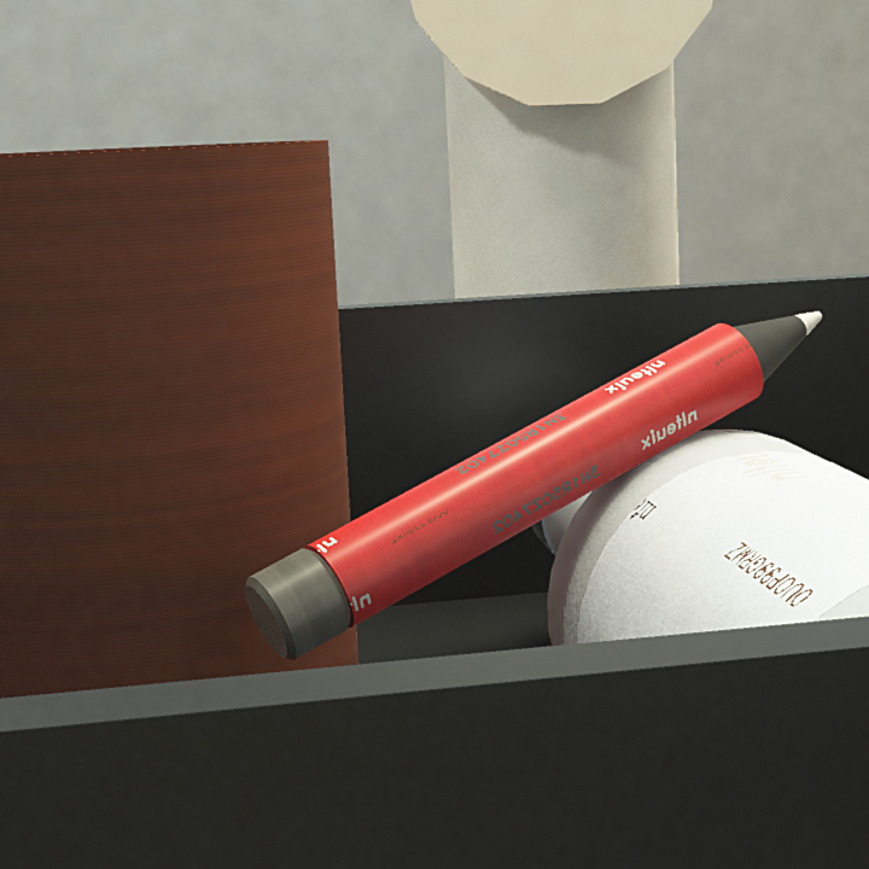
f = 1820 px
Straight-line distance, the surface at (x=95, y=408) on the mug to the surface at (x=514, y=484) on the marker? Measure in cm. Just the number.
7

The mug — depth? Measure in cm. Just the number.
28

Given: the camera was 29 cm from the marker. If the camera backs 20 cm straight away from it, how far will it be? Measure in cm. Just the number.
49

